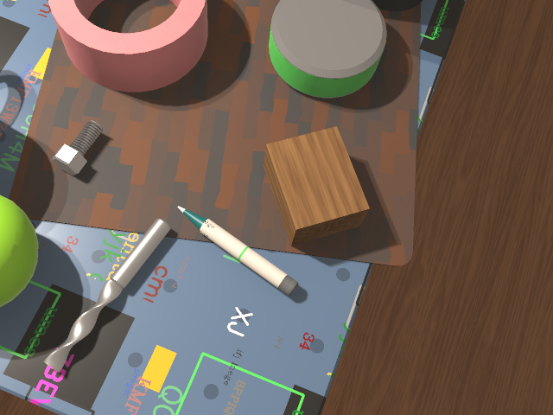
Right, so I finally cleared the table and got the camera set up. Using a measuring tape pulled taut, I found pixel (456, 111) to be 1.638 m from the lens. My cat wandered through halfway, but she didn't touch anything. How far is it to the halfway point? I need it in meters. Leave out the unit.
0.819
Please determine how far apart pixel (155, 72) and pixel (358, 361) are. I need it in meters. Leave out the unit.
0.938
